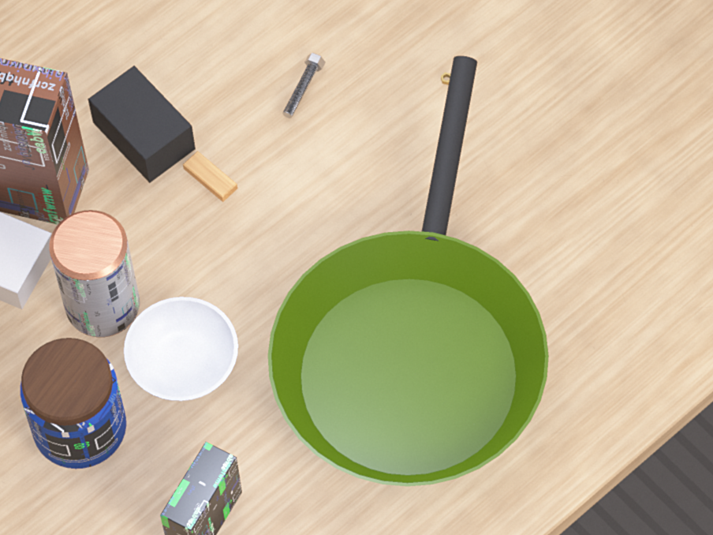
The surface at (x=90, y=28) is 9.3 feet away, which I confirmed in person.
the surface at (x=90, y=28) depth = 9.3 feet
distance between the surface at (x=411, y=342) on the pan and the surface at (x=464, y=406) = 0.3 feet
